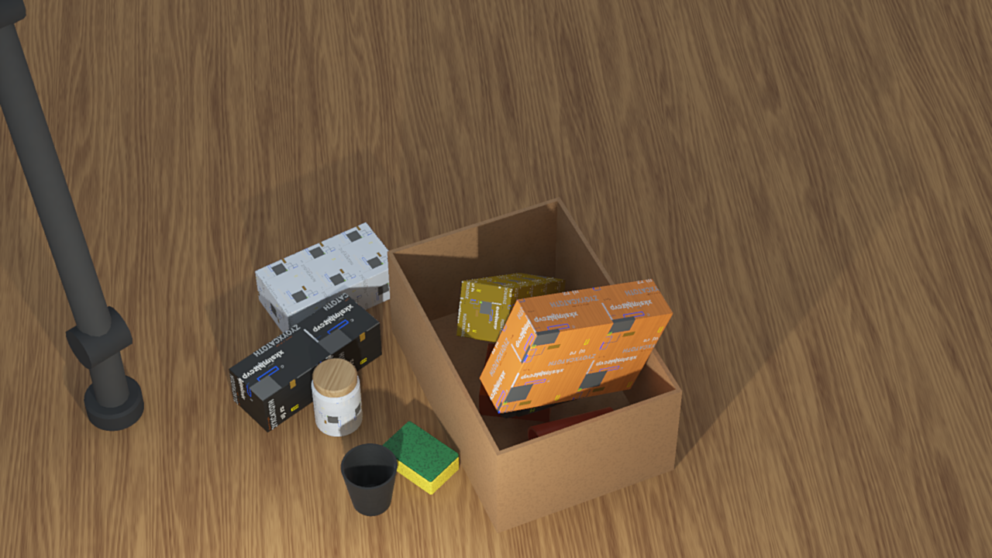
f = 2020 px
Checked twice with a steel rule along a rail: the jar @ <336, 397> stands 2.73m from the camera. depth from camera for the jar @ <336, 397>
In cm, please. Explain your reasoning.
Depth ≈ 273.0 cm (as stated)
No estimate is needed, so the answer is 273.0 cm.
